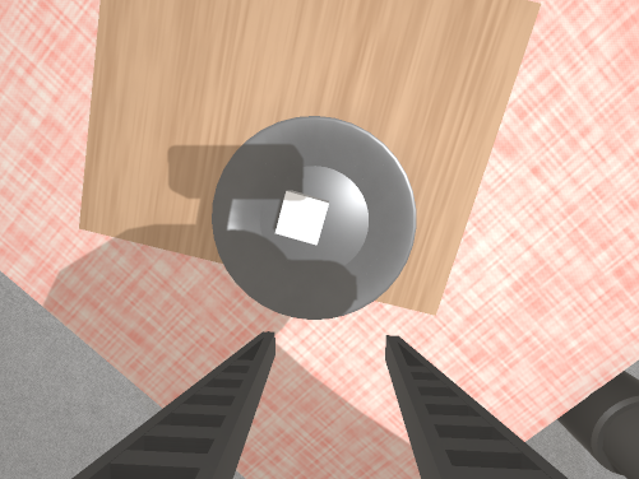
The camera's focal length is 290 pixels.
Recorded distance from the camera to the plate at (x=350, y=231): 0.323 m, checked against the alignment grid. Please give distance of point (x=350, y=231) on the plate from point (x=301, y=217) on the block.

Approximately 0.068 m

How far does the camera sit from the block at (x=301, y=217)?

Approximately 0.28 m

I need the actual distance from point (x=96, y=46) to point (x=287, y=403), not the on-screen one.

Approximately 0.454 m

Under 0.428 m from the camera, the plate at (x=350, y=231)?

Yes

